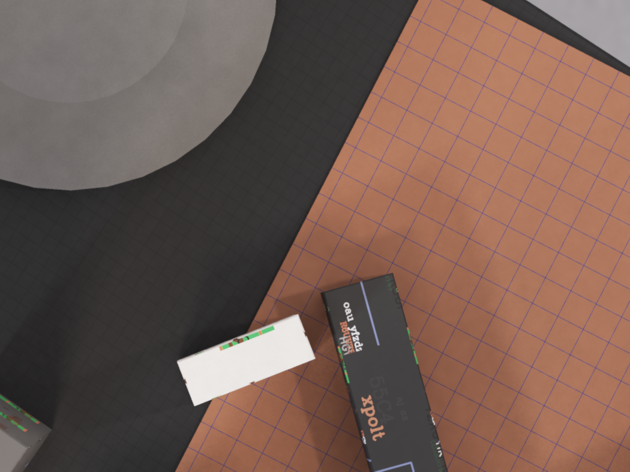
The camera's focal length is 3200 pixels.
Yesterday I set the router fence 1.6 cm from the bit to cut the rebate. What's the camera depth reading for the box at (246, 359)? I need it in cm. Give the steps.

Physical size ≈ 2.7 cm
Endpoints: (237, 337), (254, 382)
Apparent size = √((254 - 237)² + (382 - 337)²) = 48 px
Depth = focal length × physical size / apparent size = 3200 × 2.7 / 48 = 180.0 cm
